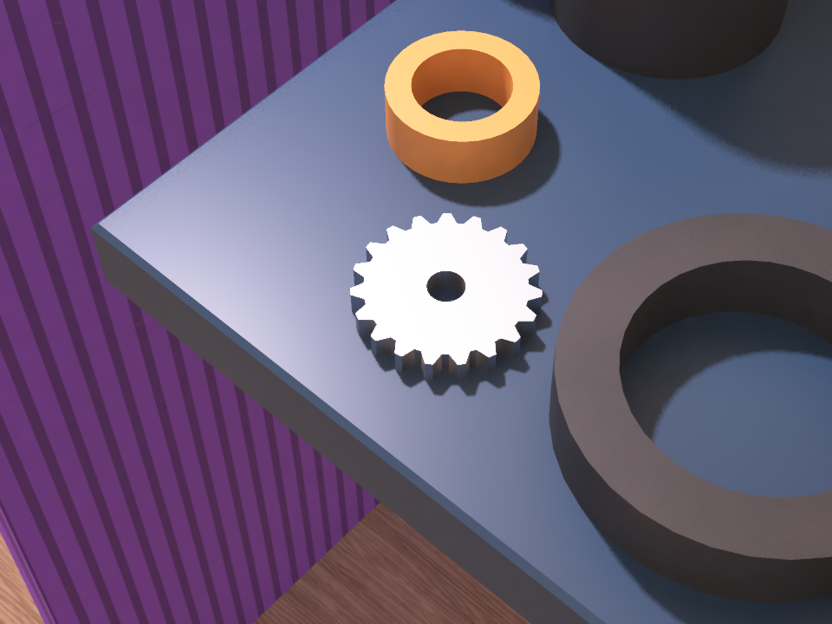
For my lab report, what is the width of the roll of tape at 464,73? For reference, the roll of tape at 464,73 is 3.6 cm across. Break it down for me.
True size ≈ 3.6 cm, as given
There's nothing to calculate: the width is 3.6 cm.
